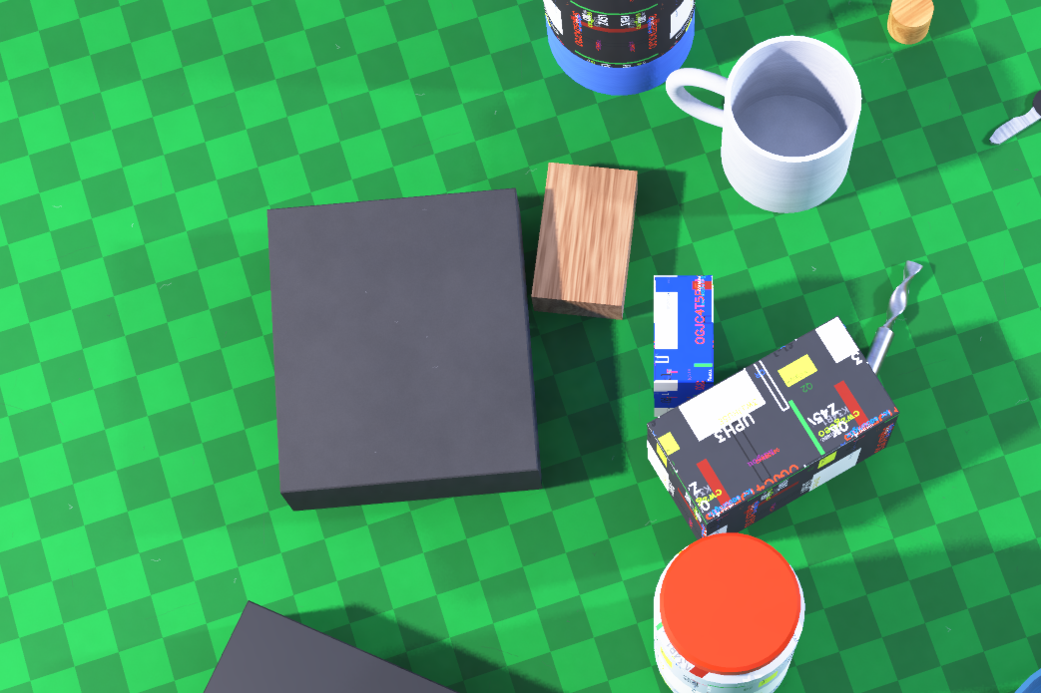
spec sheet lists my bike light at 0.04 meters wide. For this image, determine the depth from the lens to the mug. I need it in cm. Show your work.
Real span ~ 8.9 cm
Opposite edges: (721, 155), (850, 65)
Span in pixels = sqrt((850 - 721)**2 + (155 - 65)**2) = 157 px
Focal length ~ 2240 px
Depth = focal length * real span / span in pixels = 2240 * 8.9 / 157 = 127.0 cm
